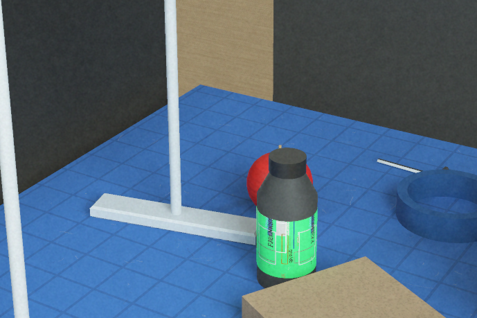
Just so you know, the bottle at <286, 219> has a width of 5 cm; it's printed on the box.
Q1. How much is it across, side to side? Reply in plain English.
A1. No need to estimate: it's 5 cm.

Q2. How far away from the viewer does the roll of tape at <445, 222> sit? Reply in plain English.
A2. That's 101 cm.

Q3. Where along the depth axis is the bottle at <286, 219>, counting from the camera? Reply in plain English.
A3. The camera is 91 cm from the bottle at <286, 219>.

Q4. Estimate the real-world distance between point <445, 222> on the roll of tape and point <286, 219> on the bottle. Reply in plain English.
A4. Straight line: 18 cm.

